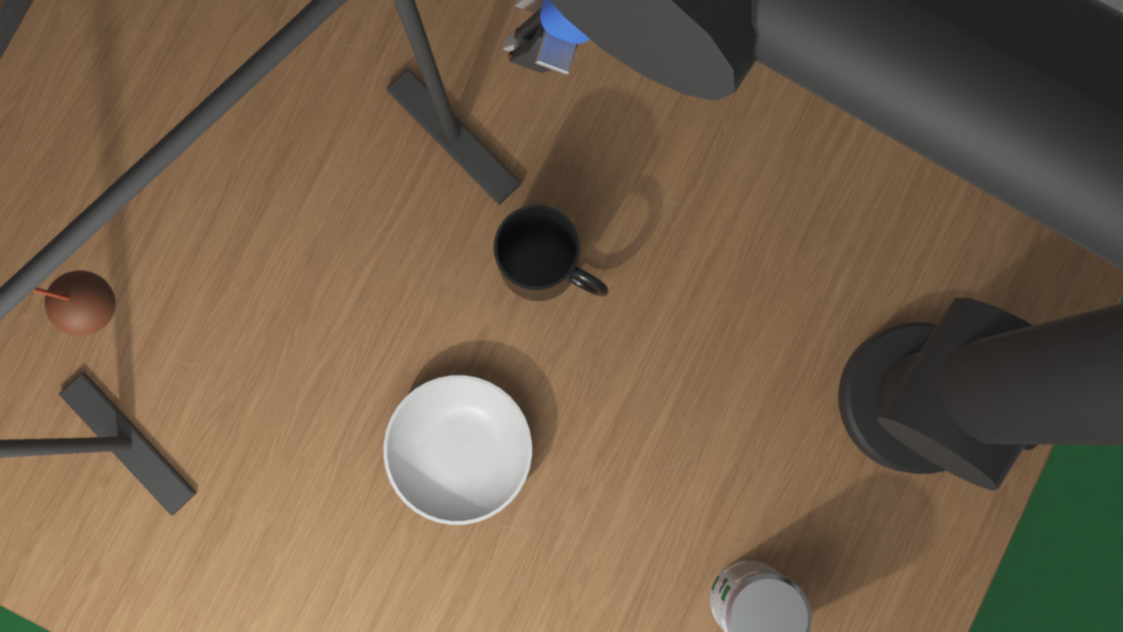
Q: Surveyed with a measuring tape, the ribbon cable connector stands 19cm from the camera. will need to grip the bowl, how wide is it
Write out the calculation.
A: Distance from the camera ≈ 107.7 cm
Edge pixels: (383, 449), (531, 449)
Size in the image = 531 - 383 = 148 px
Focal length ≈ 1150 px
True size = distance from the camera × size in the image / focal length = 107.7 × 148 / 1150 = 13.9 cm
